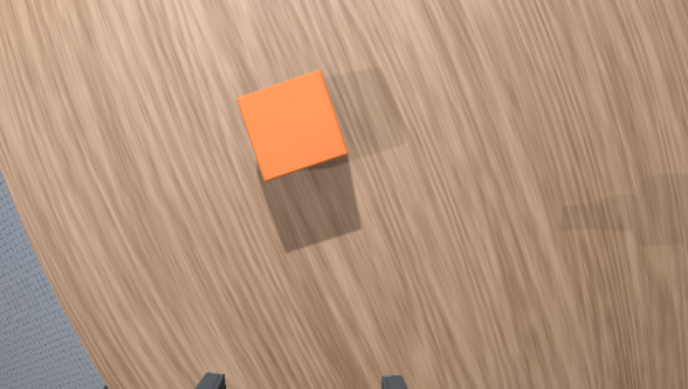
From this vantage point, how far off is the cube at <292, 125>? 24.8cm
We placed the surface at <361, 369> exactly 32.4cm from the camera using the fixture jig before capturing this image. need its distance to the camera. 32.4cm
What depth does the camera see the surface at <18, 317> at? 125.9cm
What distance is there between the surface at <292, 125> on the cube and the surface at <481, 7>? 15.3cm
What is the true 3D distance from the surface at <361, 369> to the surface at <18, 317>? 147.2cm
